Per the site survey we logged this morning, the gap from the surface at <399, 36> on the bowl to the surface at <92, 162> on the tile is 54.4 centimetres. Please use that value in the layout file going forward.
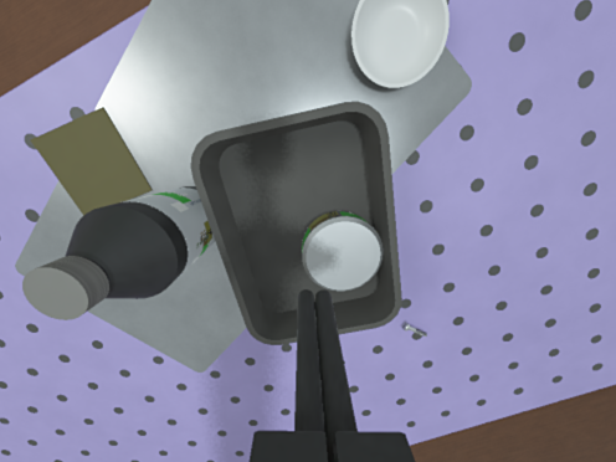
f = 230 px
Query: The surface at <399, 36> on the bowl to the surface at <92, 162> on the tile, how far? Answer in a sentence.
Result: It comes to 54.4 centimetres.
